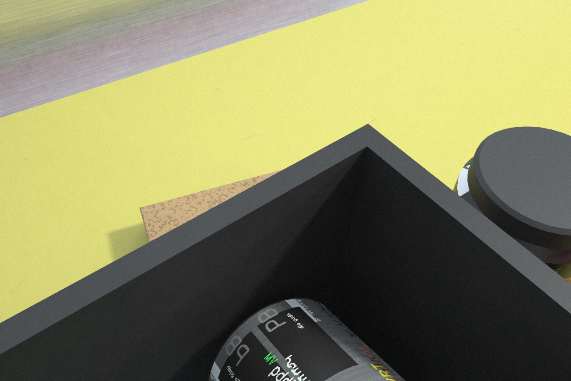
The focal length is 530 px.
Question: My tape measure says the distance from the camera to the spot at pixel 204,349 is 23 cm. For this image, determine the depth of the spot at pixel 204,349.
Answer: 23 cm

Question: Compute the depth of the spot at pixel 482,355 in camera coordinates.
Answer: 20.8 cm

